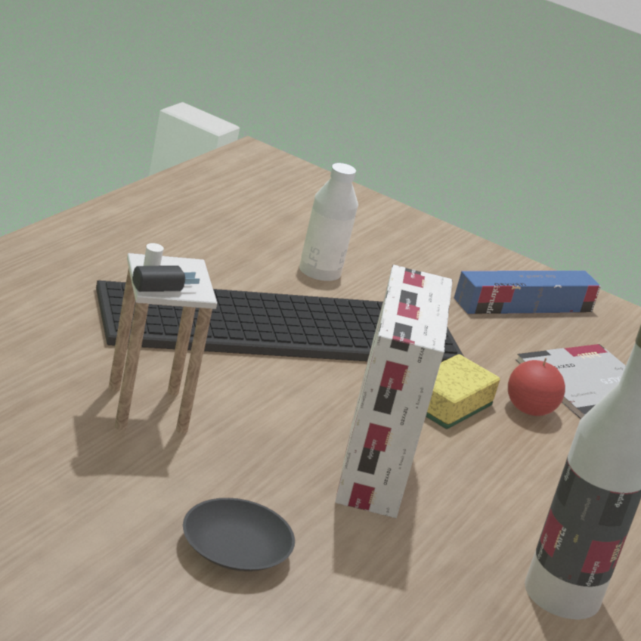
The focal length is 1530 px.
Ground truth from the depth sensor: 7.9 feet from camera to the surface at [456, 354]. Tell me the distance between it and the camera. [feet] That's 7.9 feet.
